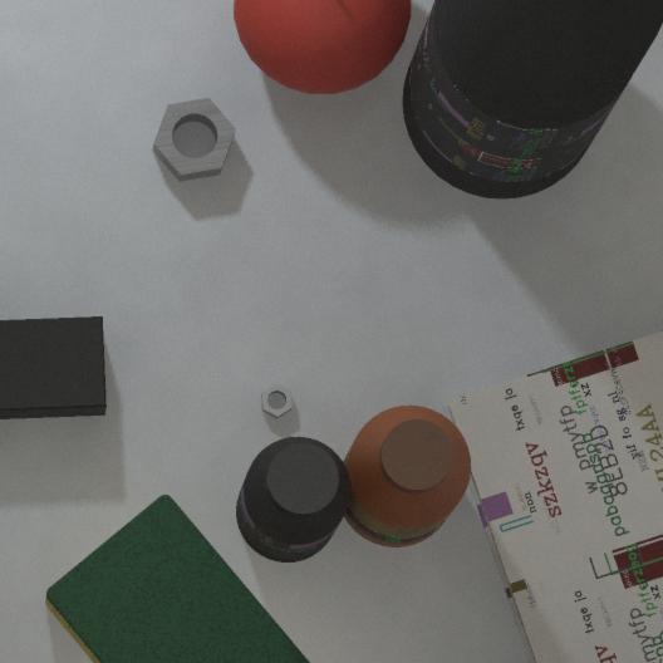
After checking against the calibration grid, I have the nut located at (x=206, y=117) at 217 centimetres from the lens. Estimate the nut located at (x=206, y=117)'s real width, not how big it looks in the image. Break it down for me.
Distance from the camera ~ 217.0 cm (given)
Endpoints: (159, 127), (227, 152)
Apparent size = sqrt((227 - 159)**2 + (152 - 127)**2) = 72 px
Focal length ~ 4900 px
True size = distance from the camera * apparent size / focal length = 217.0 * 72 / 4900 = 3.2 cm
